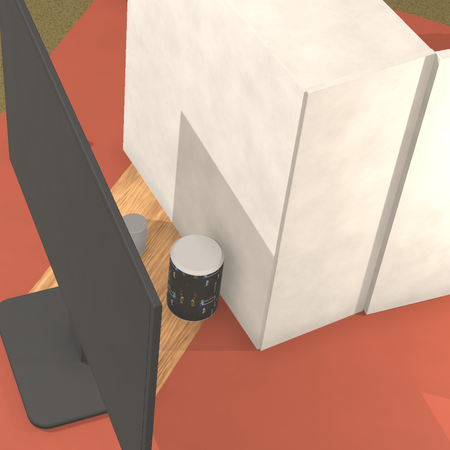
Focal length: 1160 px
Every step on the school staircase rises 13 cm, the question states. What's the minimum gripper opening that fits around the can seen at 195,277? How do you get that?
Depth ≈ 158.3 cm
Edges: (168, 274), (221, 281)
Size in pixels = √((221 - 168)² + (281 - 274)²) = 53 px
Actual size = depth · size in pixels / focal length = 158.3 · 53 / 1160 = 7.2 cm
